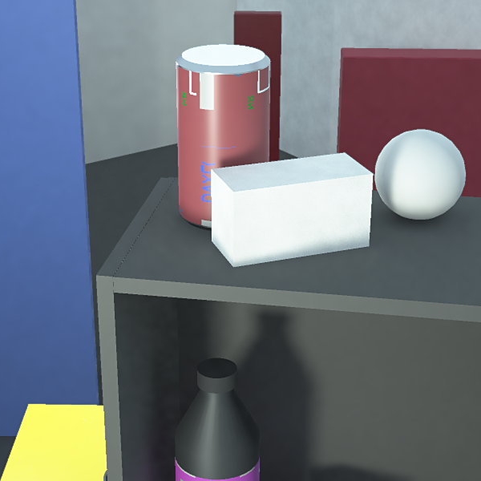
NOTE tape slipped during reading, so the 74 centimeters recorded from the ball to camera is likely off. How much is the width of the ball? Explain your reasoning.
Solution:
Depth ≈ 79.2 cm
Edges: (388, 206), (452, 142)
Apparent span = √((452 − 388)² + (206 − 142)²) = 91 px
Focal length ≈ 1100 px
Real span = depth × apparent span / focal length = 79.2 × 91 / 1100 = 6.6 cm
